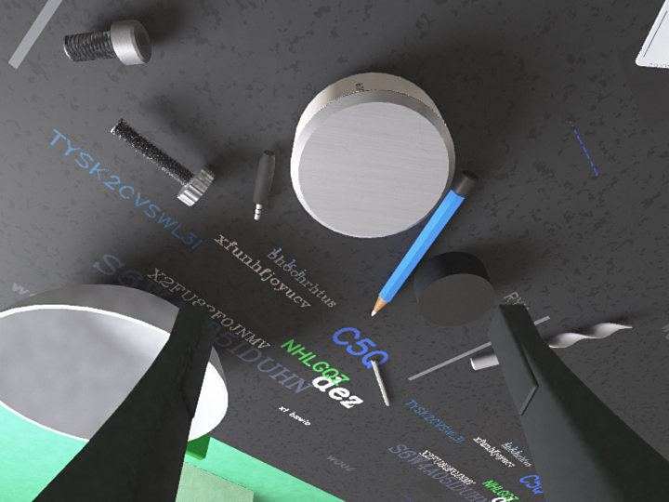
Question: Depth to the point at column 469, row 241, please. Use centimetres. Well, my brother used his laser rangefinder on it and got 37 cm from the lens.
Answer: 37

